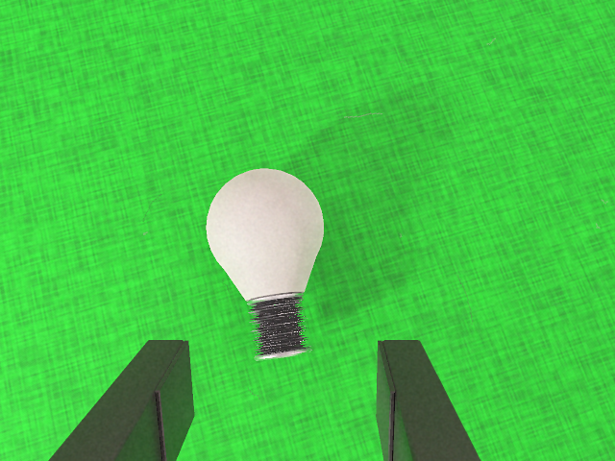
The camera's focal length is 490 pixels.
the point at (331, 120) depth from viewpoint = 0.262 meters
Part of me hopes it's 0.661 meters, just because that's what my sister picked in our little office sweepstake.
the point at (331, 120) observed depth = 0.262 meters
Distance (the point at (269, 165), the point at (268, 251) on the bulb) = 0.072 meters
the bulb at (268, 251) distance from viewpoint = 0.197 meters
